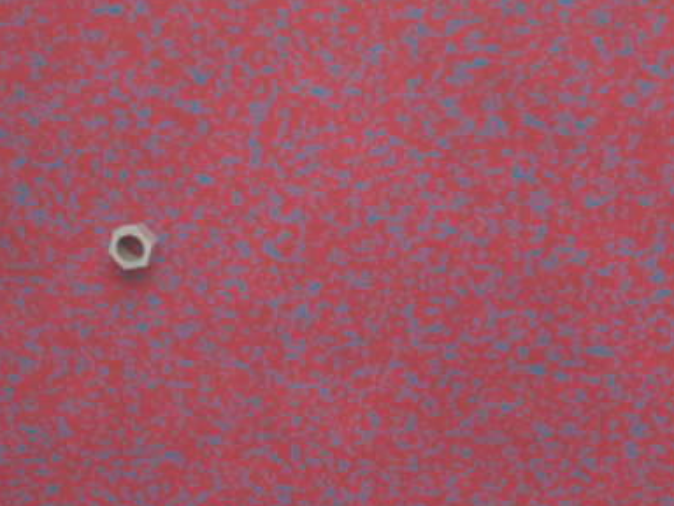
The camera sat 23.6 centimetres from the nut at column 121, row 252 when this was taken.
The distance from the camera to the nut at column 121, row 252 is 23.6 centimetres.
